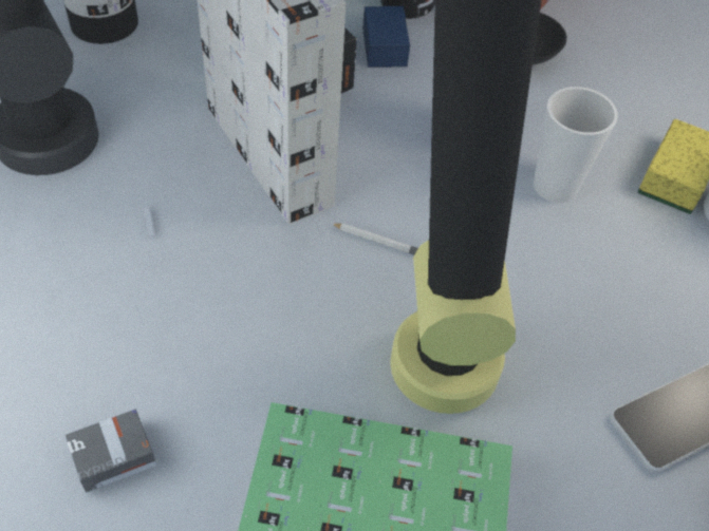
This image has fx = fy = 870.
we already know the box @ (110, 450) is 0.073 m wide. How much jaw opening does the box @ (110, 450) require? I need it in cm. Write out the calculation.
True size ≈ 7.3 cm (from the question)
So the width is 7.3 cm.
